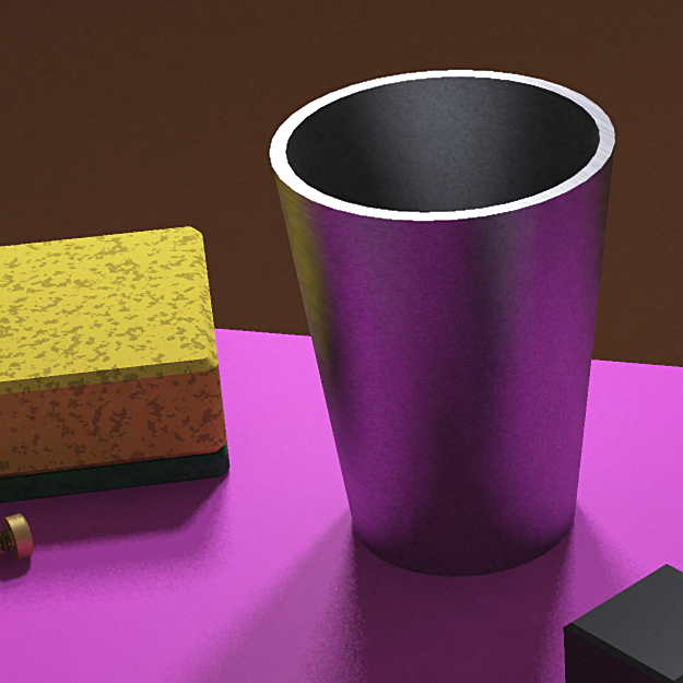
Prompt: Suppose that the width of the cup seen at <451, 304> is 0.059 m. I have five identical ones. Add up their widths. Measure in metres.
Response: 0.295 m

